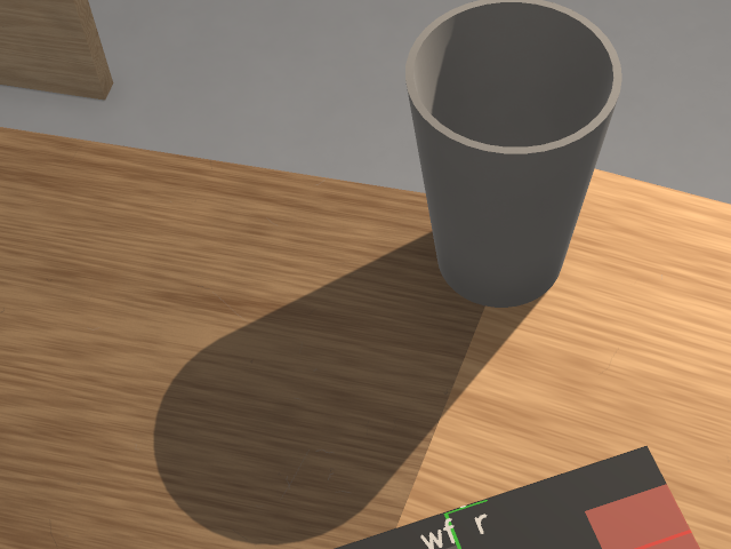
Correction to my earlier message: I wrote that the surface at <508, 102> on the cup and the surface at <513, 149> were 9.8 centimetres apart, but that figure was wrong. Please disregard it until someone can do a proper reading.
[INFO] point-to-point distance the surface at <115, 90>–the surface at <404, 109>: 41.5 centimetres.
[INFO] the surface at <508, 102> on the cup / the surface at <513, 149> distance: 8.4 centimetres.
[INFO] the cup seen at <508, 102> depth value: 50.8 centimetres.
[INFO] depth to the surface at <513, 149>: 42.9 centimetres.
